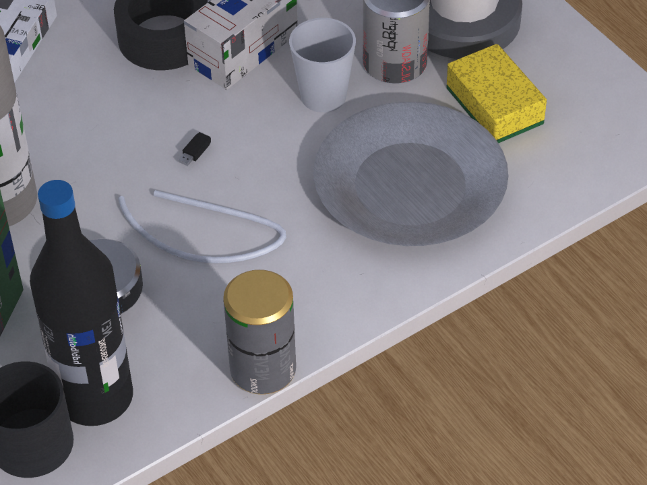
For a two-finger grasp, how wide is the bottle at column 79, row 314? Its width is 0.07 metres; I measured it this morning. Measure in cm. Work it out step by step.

Physical size = 7.0 cm (as stated)
No estimate is needed, so the answer is 7.0 cm.
